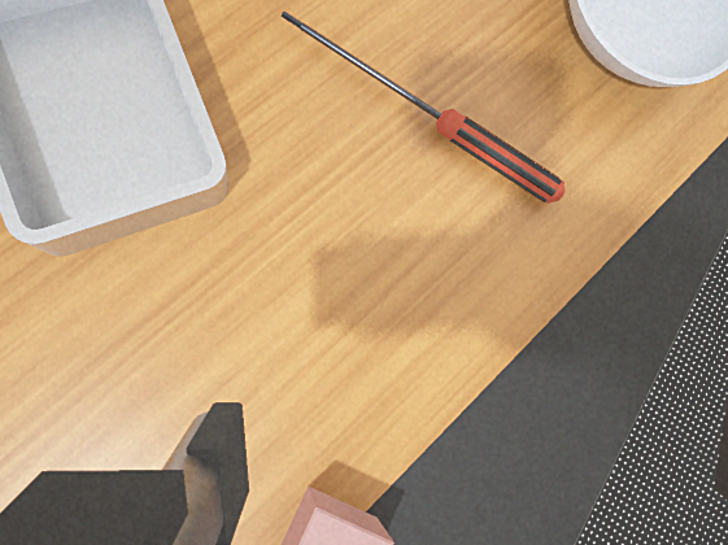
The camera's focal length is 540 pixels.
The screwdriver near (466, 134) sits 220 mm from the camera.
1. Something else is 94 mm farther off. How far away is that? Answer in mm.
314 mm
